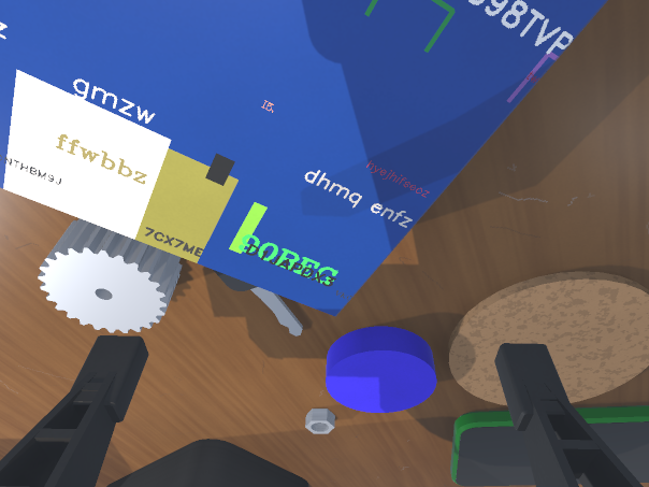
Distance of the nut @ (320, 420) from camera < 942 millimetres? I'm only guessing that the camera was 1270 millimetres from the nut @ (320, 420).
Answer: Yes.
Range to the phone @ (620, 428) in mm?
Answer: 225 millimetres.
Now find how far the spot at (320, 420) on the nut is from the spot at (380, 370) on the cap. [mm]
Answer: 58 millimetres.
